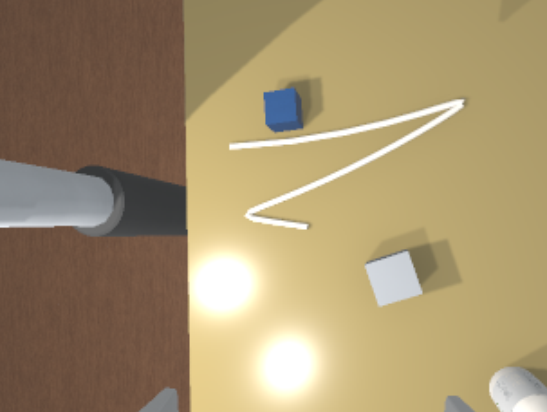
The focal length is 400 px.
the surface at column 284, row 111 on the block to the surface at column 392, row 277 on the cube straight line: 21 cm
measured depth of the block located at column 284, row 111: 44.2 cm
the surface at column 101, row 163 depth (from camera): 152.5 cm
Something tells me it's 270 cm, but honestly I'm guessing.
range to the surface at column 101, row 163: 152.5 cm
